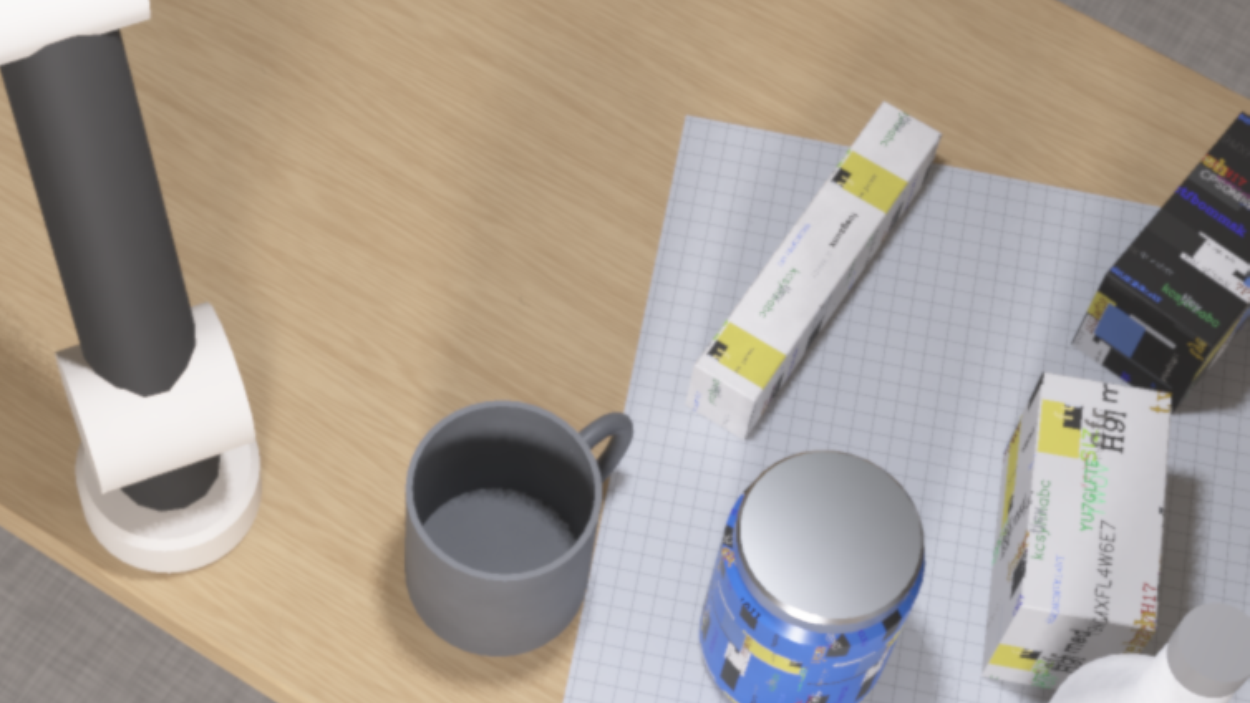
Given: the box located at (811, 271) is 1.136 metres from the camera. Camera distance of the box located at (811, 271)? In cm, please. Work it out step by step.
Depth ≈ 113.6 cm (your figure)
Answer: 113.6 cm
